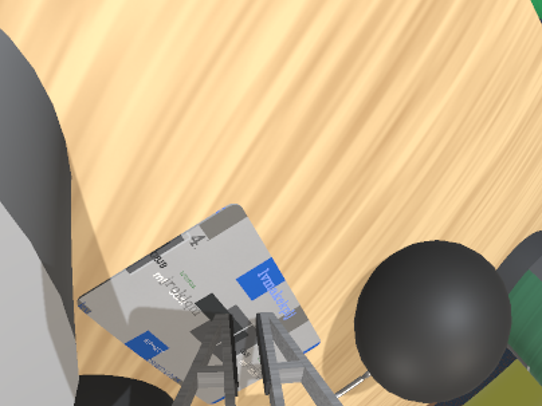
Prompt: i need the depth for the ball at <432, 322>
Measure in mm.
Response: 107

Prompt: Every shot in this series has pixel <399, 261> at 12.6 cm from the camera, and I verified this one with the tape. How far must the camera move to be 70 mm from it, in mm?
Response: 56

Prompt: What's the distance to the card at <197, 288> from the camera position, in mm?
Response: 116

